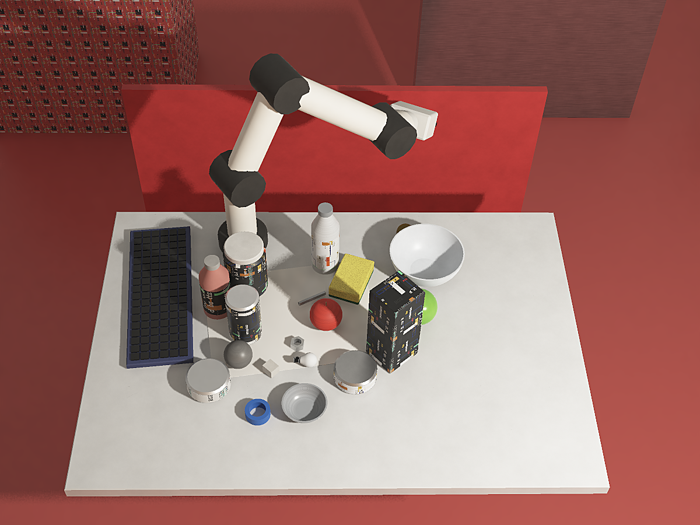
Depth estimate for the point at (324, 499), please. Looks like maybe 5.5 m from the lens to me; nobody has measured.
2.6 m
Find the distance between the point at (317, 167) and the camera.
2.5 m
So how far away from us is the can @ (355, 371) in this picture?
1.9 m
